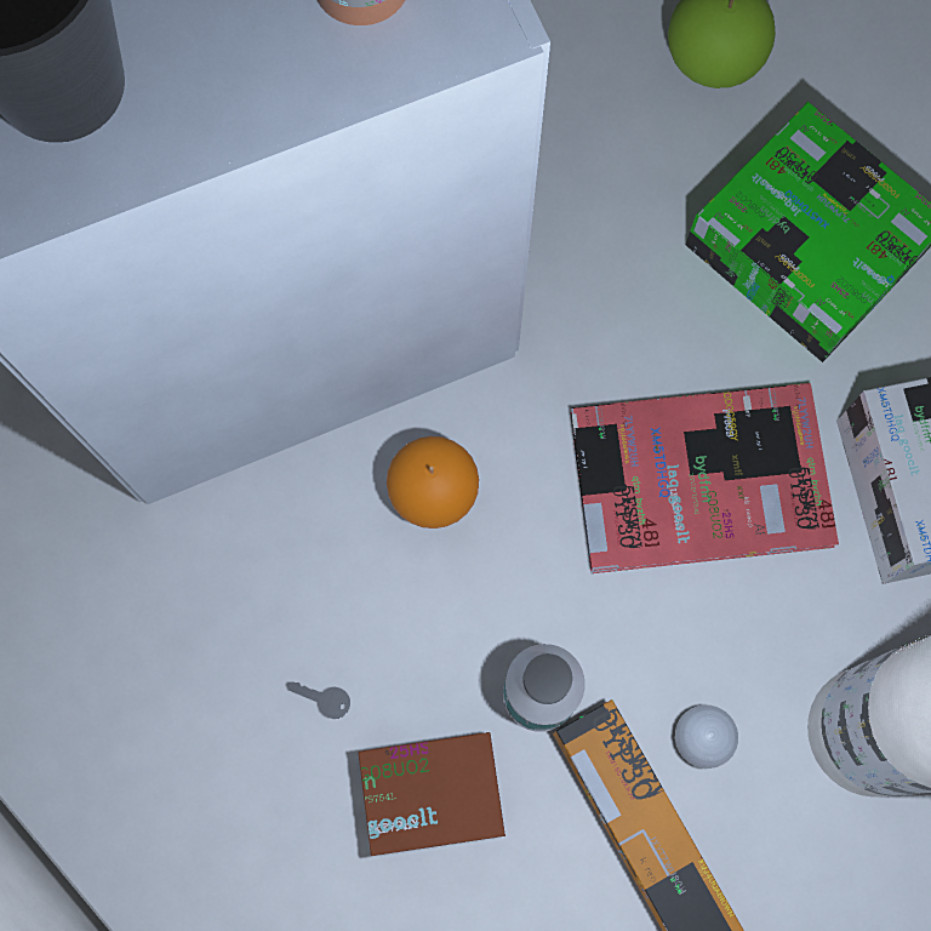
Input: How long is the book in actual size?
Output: 173 millimetres
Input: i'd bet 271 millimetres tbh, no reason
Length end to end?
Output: 173 millimetres
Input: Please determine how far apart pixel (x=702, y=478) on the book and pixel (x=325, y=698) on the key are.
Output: 304 millimetres
